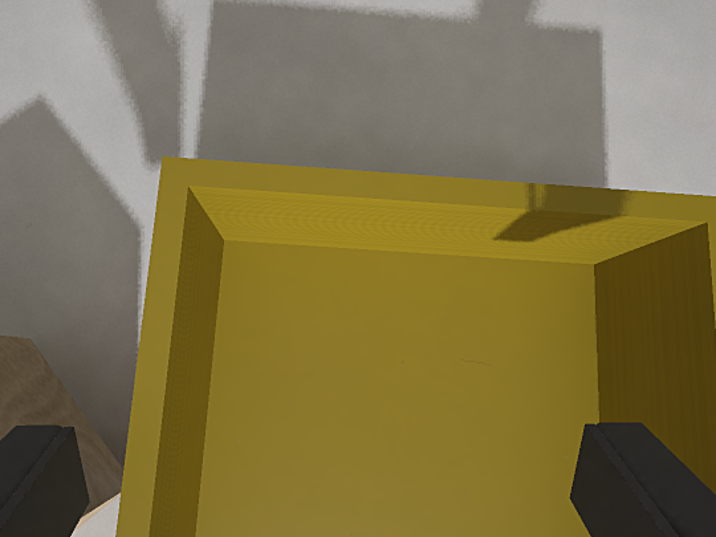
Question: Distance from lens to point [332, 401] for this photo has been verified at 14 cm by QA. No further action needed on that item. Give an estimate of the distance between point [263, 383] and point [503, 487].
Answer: About 6.9 cm

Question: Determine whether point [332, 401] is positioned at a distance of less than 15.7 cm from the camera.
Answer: Yep

